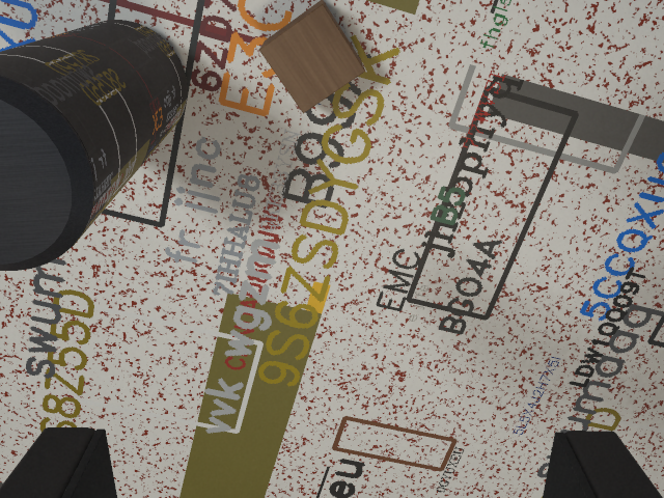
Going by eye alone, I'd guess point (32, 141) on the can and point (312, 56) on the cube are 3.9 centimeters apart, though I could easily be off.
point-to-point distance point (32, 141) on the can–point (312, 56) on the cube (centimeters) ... 12.3
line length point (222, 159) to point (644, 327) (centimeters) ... 23.8
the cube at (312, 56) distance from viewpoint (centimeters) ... 24.3
